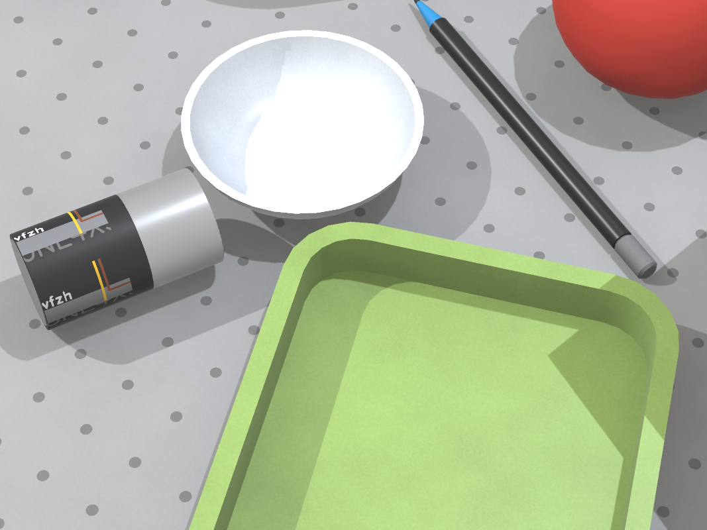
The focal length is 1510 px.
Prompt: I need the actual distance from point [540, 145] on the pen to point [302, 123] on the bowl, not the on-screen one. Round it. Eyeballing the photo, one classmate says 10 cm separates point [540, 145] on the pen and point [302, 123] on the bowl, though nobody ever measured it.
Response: Around 8 cm

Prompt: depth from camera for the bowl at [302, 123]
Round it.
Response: Around 54 cm

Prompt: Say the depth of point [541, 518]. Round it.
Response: Around 45 cm

